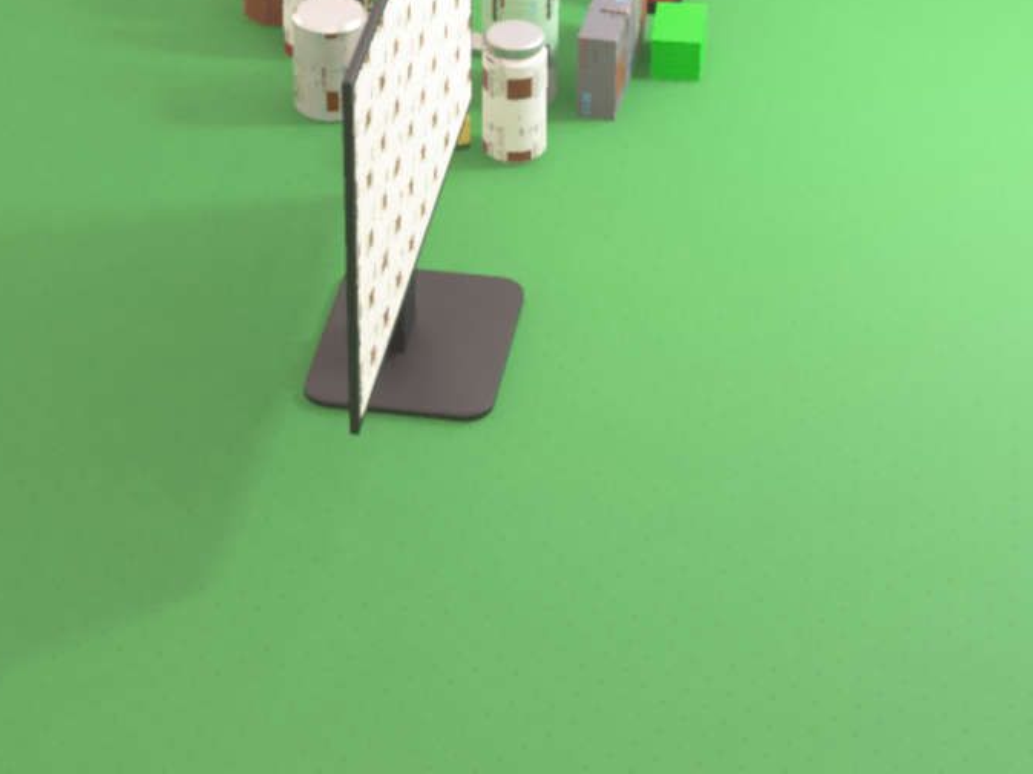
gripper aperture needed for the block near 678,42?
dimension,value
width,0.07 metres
0.07 metres
